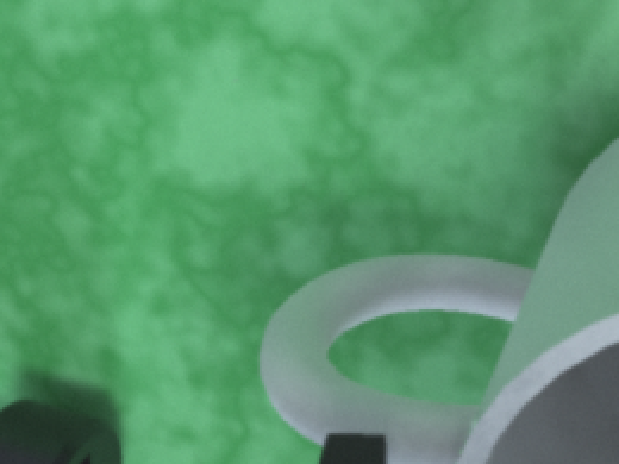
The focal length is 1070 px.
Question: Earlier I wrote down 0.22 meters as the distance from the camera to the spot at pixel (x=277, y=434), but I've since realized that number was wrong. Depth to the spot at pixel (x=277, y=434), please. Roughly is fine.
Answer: About 0.24 meters

